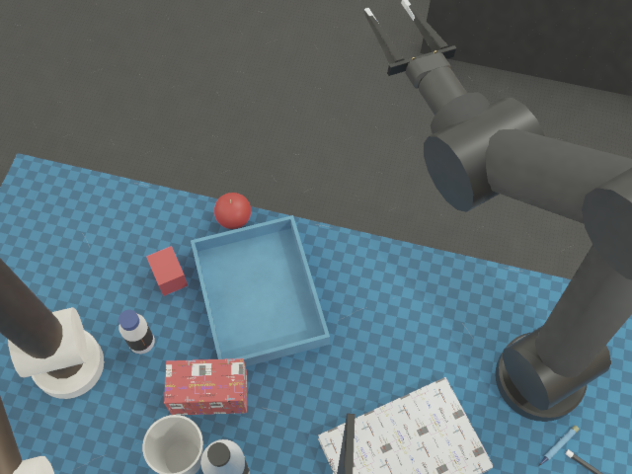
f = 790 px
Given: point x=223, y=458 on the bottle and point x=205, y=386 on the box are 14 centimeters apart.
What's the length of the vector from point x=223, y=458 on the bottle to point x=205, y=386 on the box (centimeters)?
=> I'll go with the given 14 centimeters.
